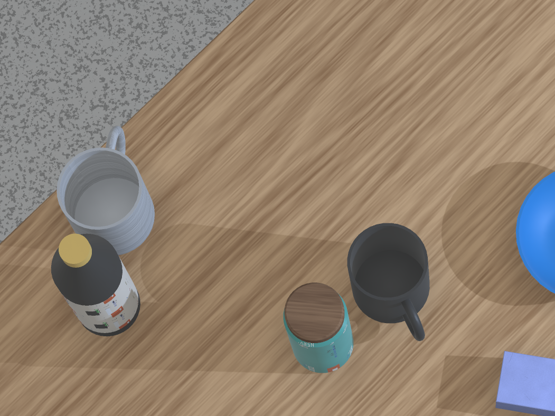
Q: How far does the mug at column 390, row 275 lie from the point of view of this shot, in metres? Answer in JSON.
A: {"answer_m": 2.36}
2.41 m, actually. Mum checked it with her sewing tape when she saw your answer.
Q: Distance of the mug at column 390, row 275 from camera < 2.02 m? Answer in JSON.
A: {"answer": false}
